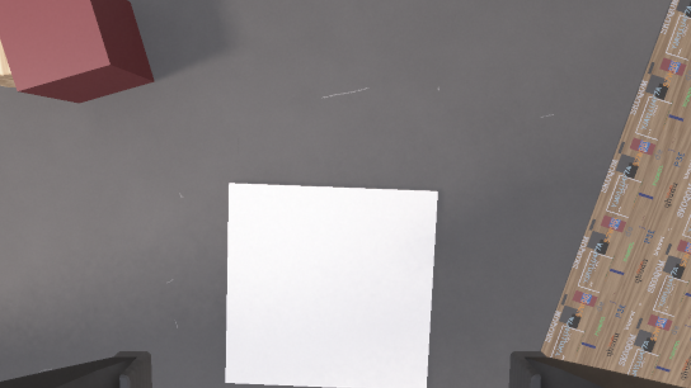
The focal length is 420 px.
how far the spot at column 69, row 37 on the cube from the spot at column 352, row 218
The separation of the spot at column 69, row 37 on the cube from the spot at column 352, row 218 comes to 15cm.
It comes to 15cm.

